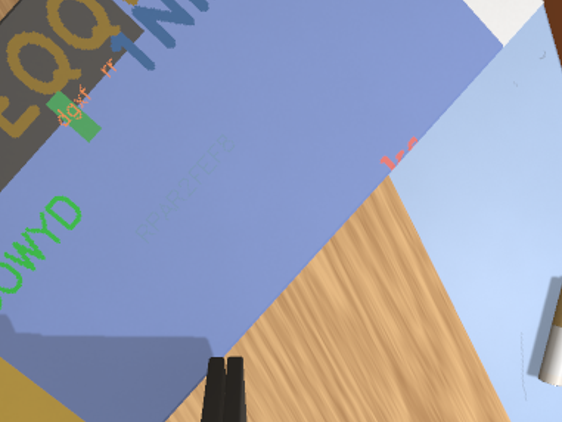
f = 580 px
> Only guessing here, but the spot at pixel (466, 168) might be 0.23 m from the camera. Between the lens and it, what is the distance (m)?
Around 0.25 m.
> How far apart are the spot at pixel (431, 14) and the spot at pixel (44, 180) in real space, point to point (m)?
Around 0.1 m.
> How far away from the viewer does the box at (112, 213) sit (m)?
The box at (112, 213) sits about 0.13 m away.
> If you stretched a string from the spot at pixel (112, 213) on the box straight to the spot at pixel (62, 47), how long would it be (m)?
Looks like 0.04 m.
